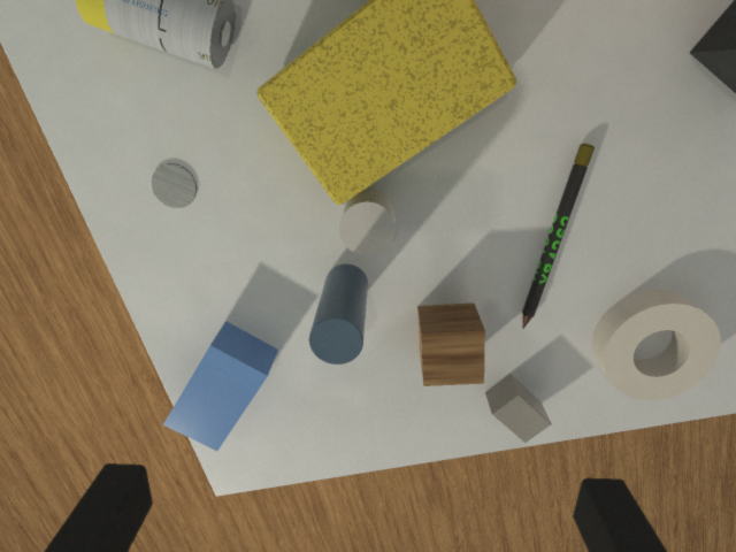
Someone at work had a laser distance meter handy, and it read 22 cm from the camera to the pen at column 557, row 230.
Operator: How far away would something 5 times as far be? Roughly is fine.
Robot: 110 cm
